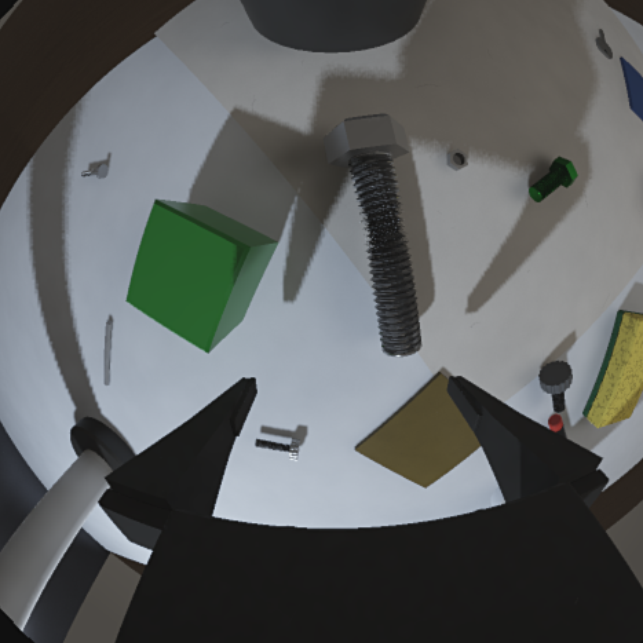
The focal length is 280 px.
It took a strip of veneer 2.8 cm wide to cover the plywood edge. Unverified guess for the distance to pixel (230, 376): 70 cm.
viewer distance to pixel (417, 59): 9.4 cm
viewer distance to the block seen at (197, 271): 9.3 cm
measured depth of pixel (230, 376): 15.9 cm
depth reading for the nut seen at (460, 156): 10.9 cm
